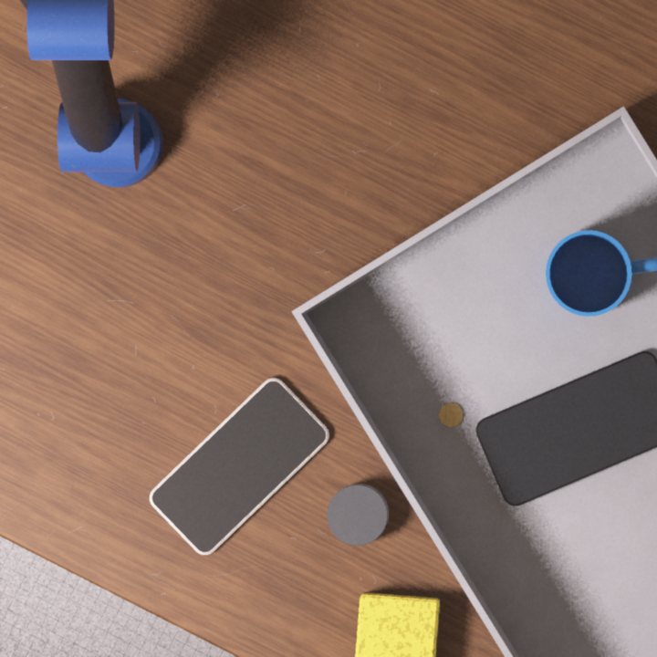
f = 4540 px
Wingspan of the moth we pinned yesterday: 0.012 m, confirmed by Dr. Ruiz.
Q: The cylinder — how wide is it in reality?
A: approximately 0.05 m
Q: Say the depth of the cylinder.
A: approximately 3.54 m
